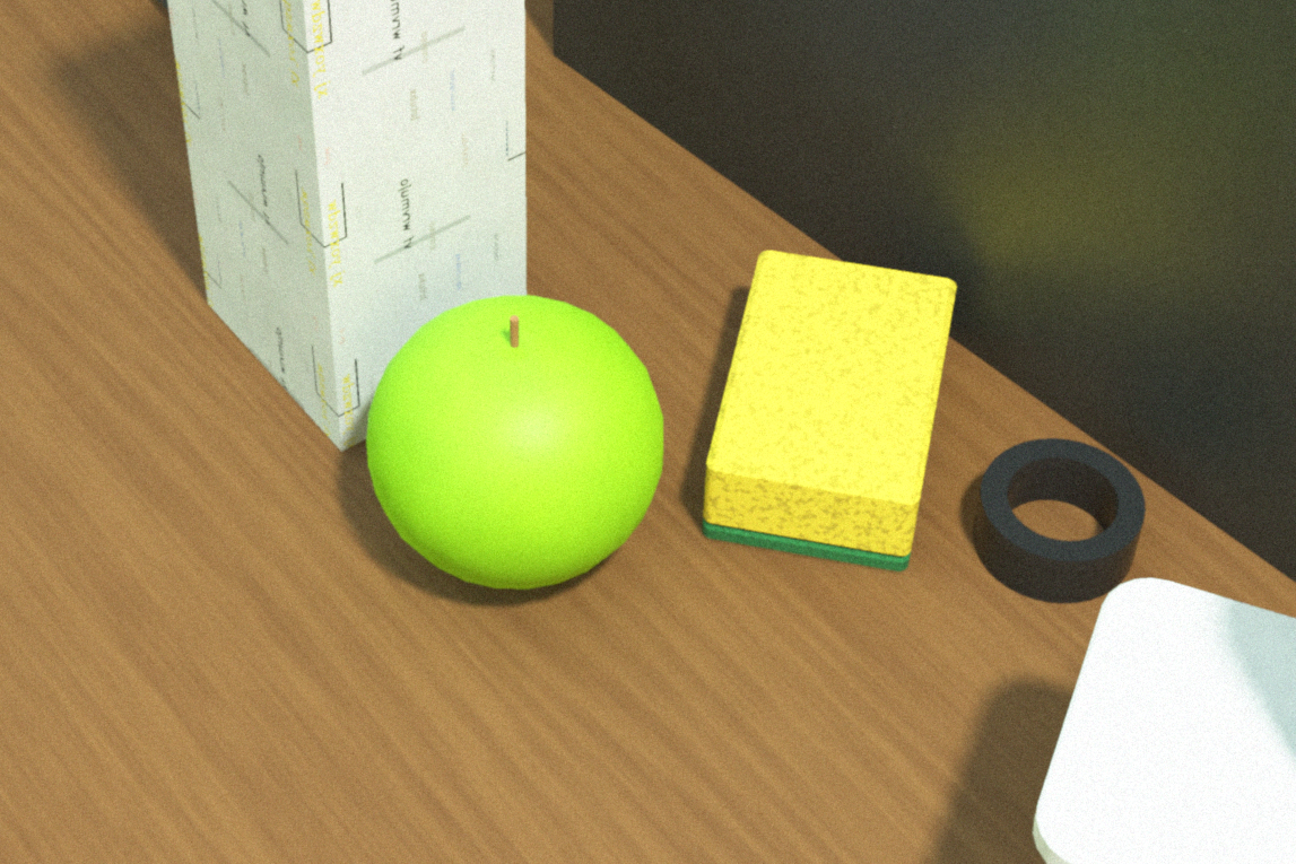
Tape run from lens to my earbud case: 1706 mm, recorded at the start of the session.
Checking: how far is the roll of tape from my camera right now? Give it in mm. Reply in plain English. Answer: Seen from the camera, the roll of tape lies at a depth of 721 mm.
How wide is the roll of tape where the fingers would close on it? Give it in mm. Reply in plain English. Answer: Edge to edge, the roll of tape spans 46 mm.
